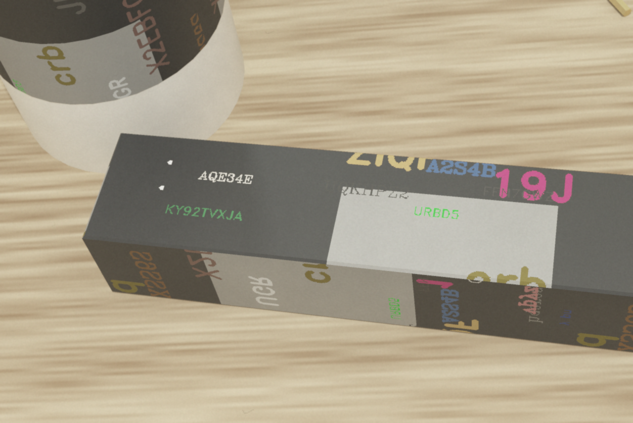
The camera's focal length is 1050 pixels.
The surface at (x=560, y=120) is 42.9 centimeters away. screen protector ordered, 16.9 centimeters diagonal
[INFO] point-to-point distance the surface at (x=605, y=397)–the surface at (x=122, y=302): 18.3 centimeters
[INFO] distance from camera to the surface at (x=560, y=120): 42.9 centimeters
